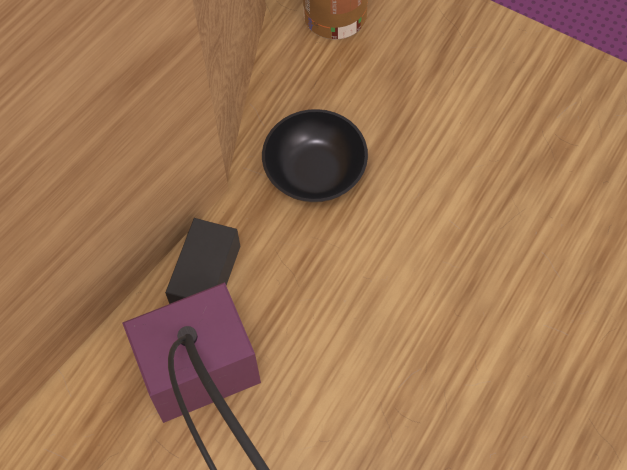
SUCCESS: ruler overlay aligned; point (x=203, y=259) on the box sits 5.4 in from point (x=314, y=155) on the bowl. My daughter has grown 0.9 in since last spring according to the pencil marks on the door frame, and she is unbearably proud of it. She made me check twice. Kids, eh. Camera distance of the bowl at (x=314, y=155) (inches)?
36.2 in
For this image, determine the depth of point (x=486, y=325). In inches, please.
33.7 in
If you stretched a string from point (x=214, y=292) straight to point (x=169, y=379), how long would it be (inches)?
2.8 in
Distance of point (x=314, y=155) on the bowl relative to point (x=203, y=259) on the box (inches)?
5.4 in
